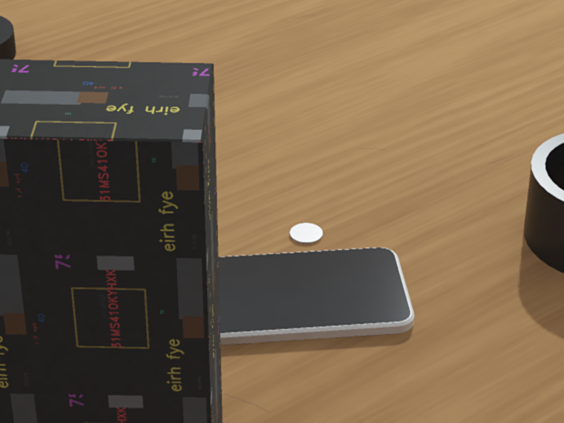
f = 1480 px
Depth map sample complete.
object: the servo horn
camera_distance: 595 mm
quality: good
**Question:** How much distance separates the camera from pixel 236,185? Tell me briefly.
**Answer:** Roughly 931 mm.

